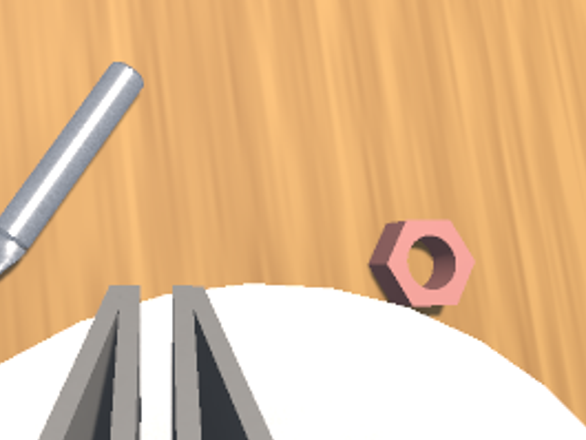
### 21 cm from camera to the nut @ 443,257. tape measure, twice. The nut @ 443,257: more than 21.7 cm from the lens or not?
no

